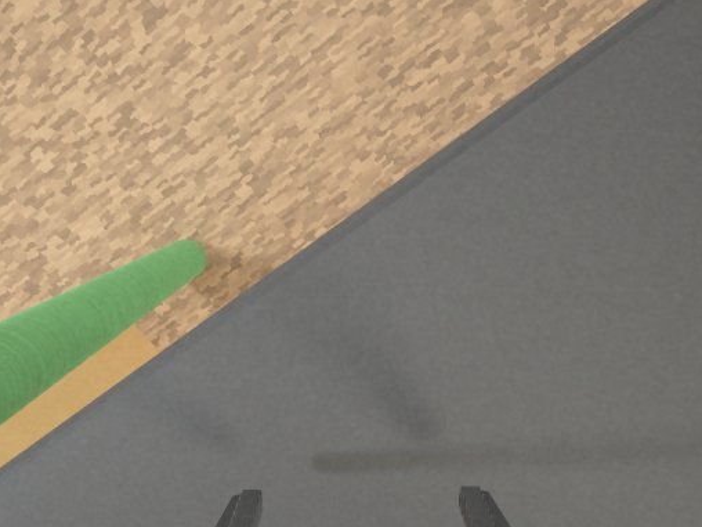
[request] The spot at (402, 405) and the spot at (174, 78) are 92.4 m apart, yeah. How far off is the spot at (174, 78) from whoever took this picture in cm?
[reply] 87.4 centimetres
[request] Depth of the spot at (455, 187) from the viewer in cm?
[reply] 13.5 centimetres
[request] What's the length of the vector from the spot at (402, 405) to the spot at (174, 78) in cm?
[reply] It looks closer to 92.4 centimetres, so I'd double-check that 92.4 m.
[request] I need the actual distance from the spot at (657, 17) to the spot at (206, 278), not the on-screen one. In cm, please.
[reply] 95.2 centimetres
